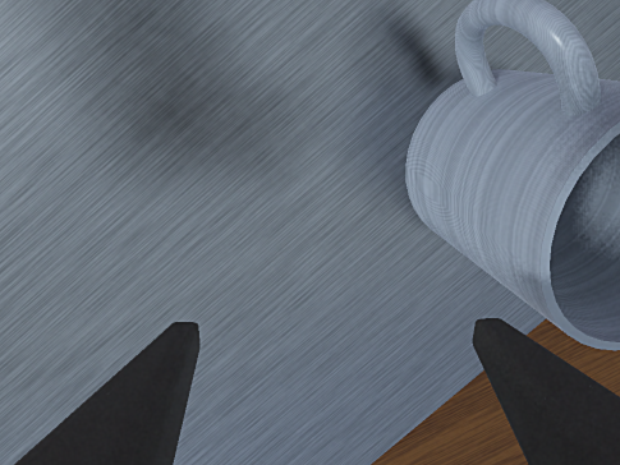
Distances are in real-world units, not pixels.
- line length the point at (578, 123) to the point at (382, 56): 8.3 cm
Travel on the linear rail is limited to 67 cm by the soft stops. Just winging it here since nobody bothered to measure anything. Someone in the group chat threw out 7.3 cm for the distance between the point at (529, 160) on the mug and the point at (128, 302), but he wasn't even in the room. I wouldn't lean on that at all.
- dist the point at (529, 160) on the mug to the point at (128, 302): 16.2 cm
